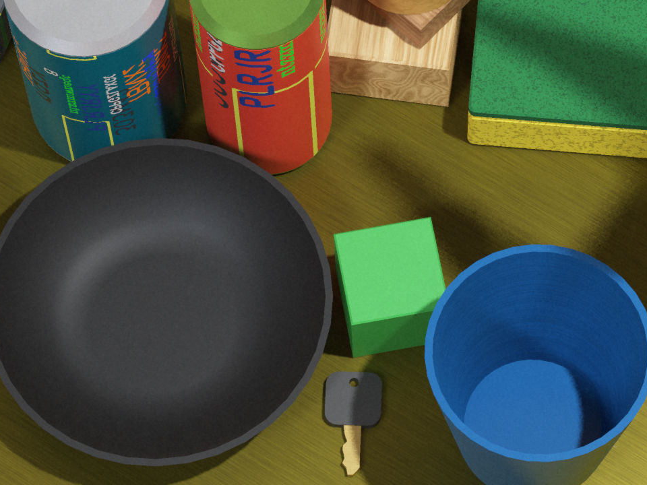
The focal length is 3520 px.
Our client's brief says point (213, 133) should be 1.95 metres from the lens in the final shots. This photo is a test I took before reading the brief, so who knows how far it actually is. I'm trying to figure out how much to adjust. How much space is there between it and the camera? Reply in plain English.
About 1.46 metres from the camera.
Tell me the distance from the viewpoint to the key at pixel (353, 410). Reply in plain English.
Roughly 1.43 metres from the viewpoint.
